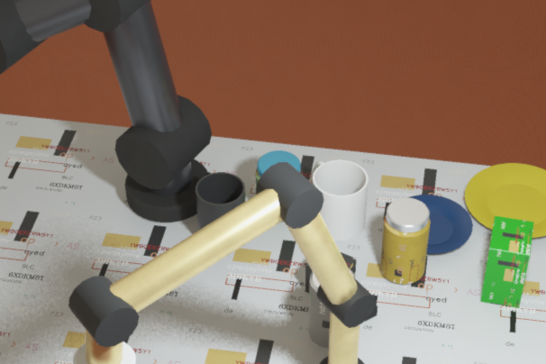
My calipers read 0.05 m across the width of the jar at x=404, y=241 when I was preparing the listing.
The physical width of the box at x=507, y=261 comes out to 0.04 m.
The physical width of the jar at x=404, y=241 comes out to 0.05 m.
